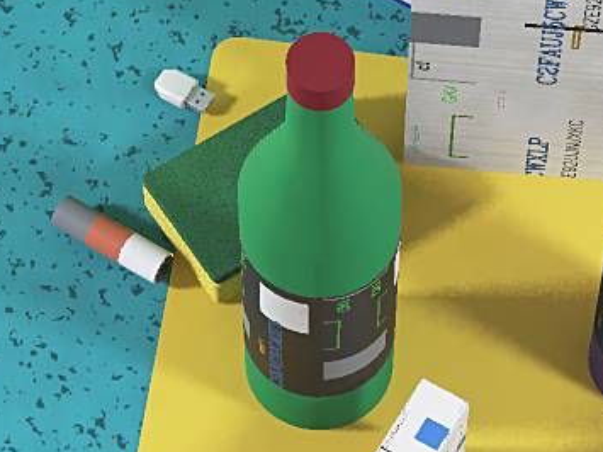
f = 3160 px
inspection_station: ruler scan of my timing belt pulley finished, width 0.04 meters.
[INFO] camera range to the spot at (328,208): 1.42 meters.
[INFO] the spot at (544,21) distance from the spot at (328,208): 0.18 meters.
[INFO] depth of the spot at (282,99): 1.66 meters.
